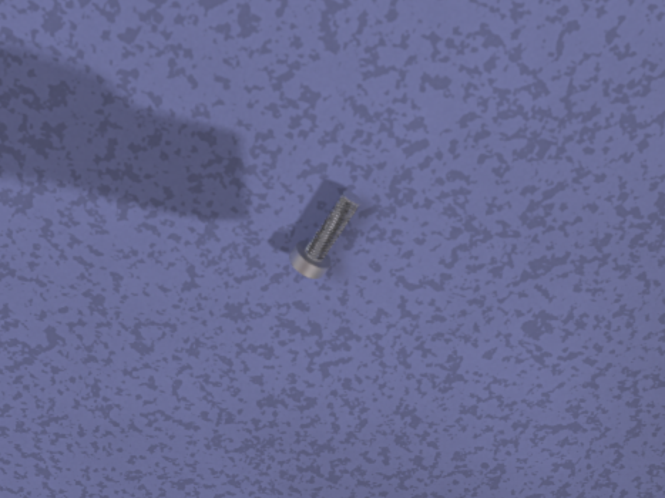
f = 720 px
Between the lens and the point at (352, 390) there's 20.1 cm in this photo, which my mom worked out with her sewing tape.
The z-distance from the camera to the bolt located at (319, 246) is 16.7 cm.
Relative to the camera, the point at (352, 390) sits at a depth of 20.1 cm.
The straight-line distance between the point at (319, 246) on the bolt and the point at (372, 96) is 3.7 cm.
